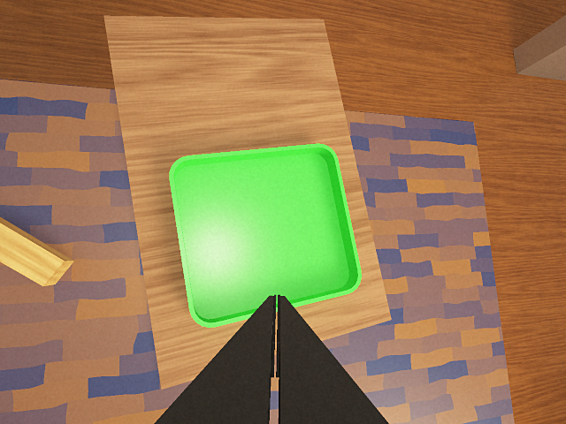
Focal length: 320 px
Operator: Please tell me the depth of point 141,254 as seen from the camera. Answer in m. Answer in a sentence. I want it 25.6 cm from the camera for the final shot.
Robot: In camera coordinates, point 141,254 has a depth of 0.341 m.
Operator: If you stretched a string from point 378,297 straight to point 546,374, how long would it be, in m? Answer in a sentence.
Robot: Taking depth into account, point 378,297 and point 546,374 are 1.337 m apart.
